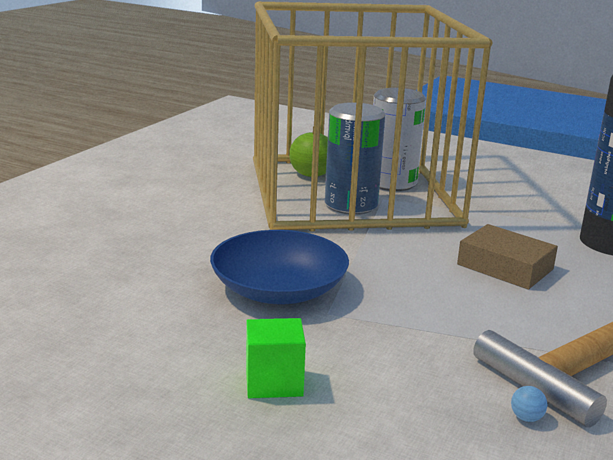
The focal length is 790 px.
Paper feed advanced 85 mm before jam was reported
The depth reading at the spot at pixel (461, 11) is 4601 mm.
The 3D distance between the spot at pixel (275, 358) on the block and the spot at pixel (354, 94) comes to 565 mm.
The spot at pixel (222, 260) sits 772 mm from the camera.
